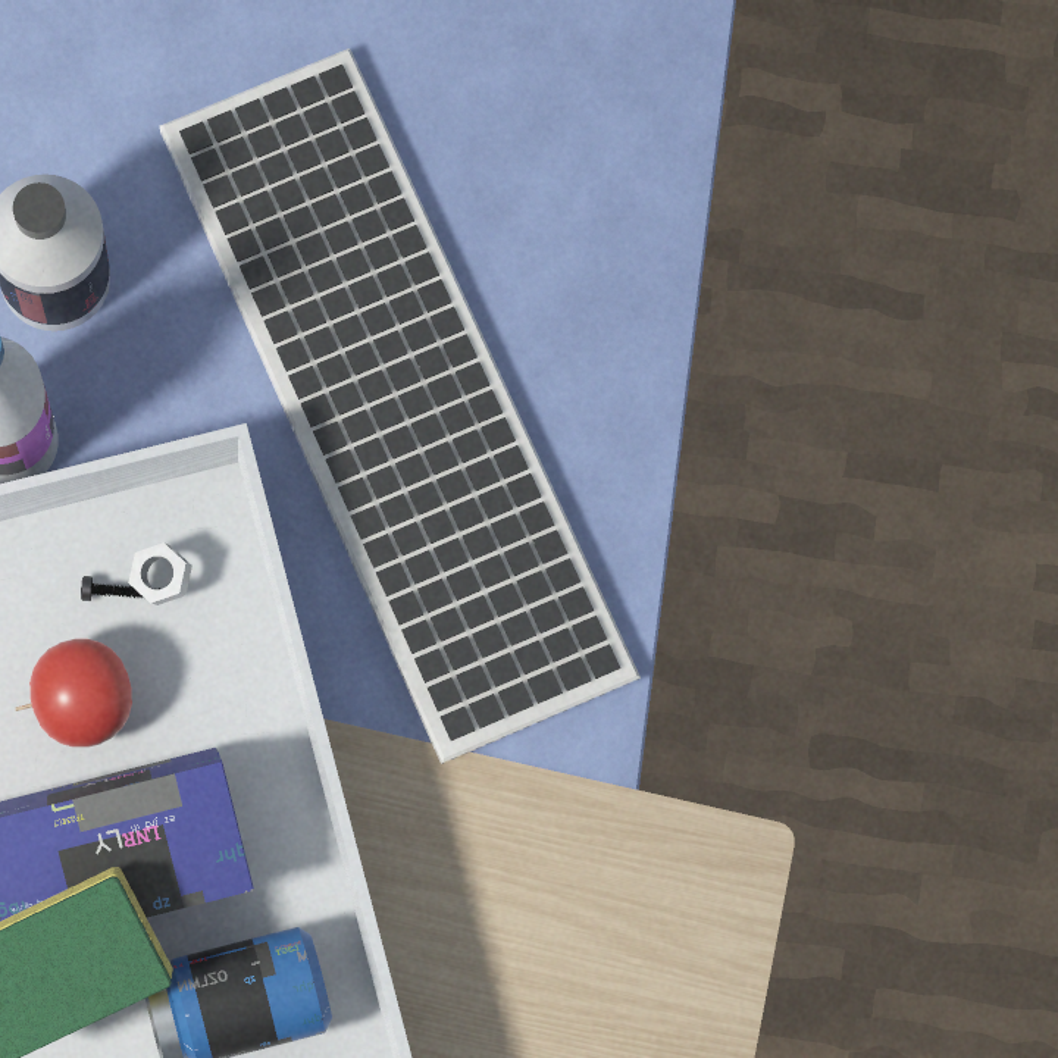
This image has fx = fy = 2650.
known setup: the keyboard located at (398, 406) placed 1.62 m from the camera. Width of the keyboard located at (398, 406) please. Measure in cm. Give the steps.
Depth = 162.0 cm, as given
Opposite edges: (300, 446), (493, 360)
Apparent size = √((493 − 300)² + (446 − 360)²) = 211 px
Real size = depth × apparent size / focal length = 162.0 × 211 / 2650 = 12.9 cm
